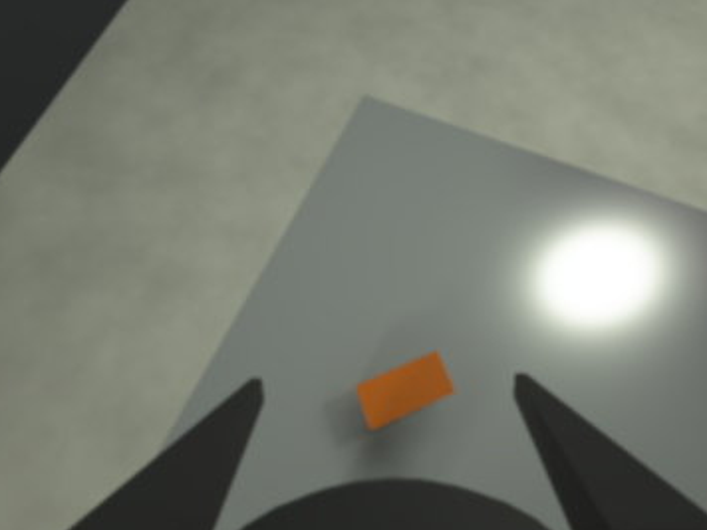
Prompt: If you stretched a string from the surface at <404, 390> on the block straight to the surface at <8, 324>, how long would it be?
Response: 13.4 in

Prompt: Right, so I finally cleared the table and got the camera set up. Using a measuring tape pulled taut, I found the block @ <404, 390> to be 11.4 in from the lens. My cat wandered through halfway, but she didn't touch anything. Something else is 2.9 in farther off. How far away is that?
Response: 14.3 in

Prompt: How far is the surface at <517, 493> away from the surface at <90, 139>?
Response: 20.5 in

